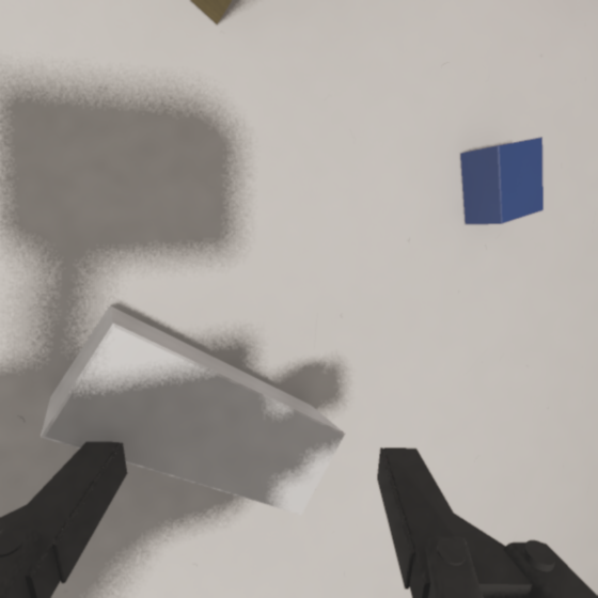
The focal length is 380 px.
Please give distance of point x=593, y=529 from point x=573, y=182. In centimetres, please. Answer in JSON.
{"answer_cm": 27.8}

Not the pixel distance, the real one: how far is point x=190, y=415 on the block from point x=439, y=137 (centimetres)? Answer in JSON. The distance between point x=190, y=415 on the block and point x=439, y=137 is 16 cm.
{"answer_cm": 16}

